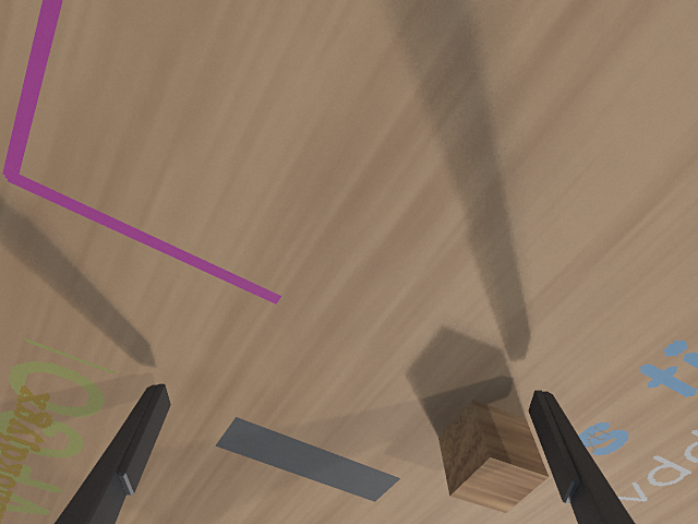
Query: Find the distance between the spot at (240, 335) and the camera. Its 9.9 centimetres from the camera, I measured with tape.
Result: 9.9 centimetres
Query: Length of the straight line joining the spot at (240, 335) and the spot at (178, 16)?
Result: 5.9 centimetres
